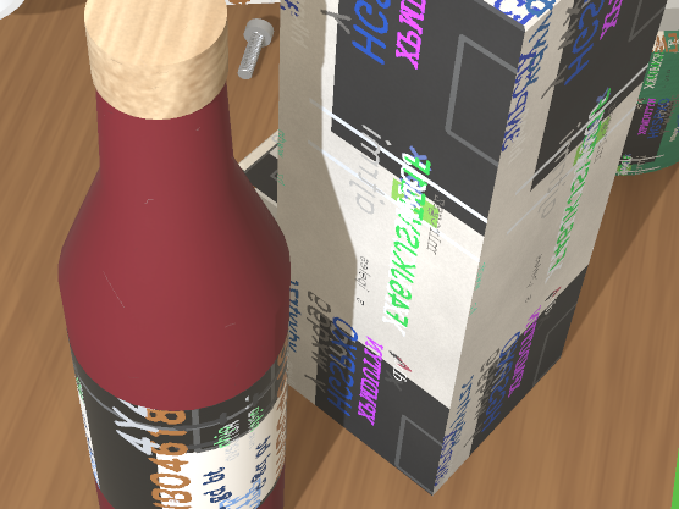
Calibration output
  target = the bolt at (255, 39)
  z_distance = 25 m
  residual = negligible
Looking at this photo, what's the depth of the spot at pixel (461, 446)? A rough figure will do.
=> 20 in
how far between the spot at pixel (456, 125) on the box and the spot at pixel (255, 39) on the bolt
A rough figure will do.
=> 10 in
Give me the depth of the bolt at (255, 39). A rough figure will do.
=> About 25 in, going by the photo. Is 25 m a typo?
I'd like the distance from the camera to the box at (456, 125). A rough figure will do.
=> 15 in
